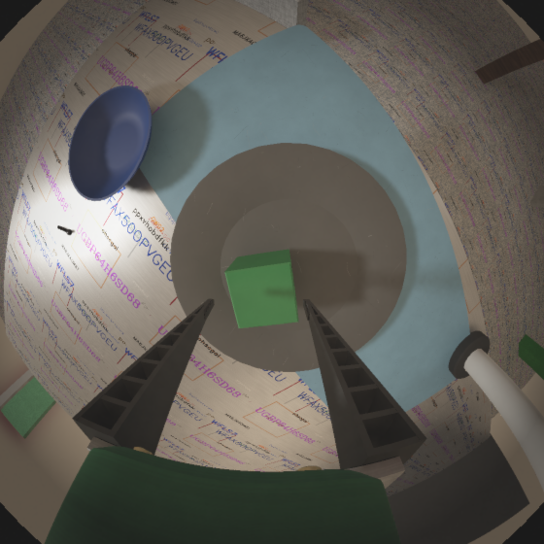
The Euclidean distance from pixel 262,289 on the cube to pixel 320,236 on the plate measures 84 millimeters.
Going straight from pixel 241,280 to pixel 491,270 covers 1916 millimeters.
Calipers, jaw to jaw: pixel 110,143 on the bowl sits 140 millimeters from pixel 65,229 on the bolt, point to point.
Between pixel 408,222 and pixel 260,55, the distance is 233 millimeters.
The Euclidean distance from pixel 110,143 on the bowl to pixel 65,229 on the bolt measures 140 millimeters.
